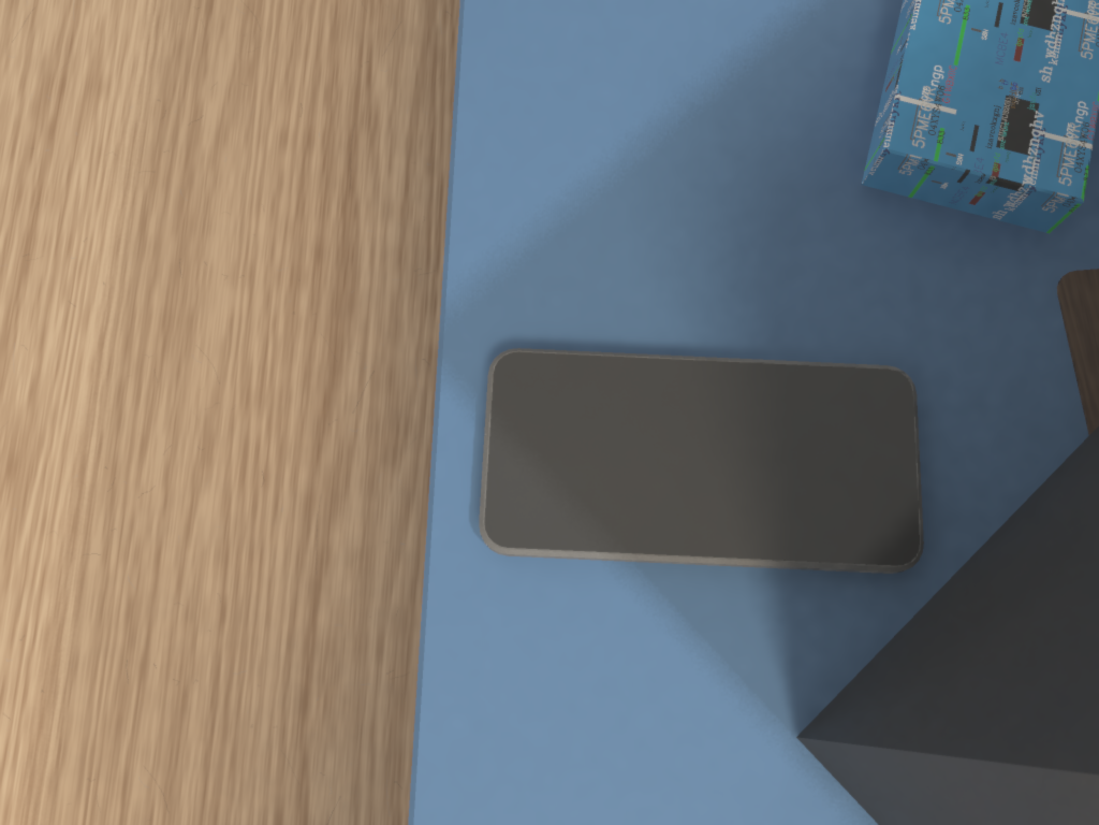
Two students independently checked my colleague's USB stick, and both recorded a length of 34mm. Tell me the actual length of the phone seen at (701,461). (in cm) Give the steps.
Depth ≈ 37.8 cm
Endpoints: (483, 450), (919, 470)
Size in the image = sqrt((919 - 483)^2 + (470 - 450)^2) = 436 px
Focal length ≈ 1080 px
Actual size = depth * size in the image / focal length = 37.8 * 436 / 1080 = 15.3 cm
